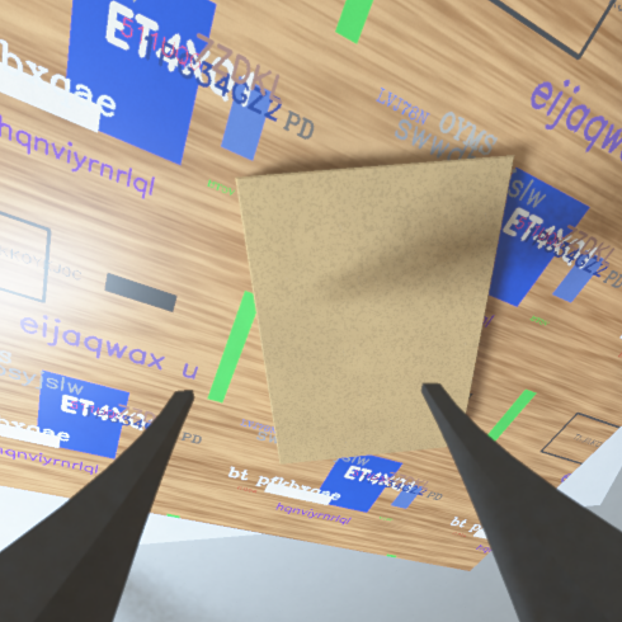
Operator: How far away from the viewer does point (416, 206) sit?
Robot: Its depth is about 138 mm.
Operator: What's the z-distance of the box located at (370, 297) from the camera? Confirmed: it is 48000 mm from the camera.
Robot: 48000 mm can't be right. It looks like about 154 mm.
